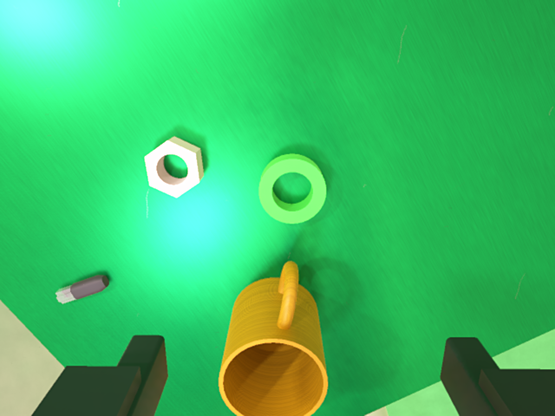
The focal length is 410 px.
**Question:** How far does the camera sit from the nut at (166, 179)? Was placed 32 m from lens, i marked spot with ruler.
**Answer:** I think there's been a mix-up: it looks like 32.5 centimeters, not 32 m.

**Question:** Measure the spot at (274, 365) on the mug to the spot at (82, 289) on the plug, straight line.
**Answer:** about 18 centimeters

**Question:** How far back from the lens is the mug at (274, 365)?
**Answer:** about 36.9 centimeters

